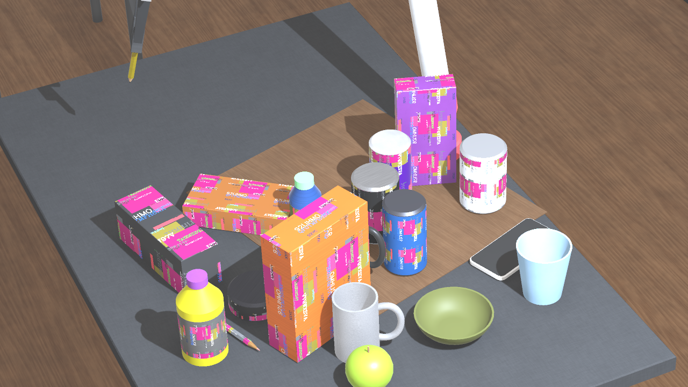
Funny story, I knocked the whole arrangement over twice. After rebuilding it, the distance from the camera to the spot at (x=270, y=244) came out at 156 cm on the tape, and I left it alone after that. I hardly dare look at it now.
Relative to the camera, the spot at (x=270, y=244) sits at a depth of 156 cm.
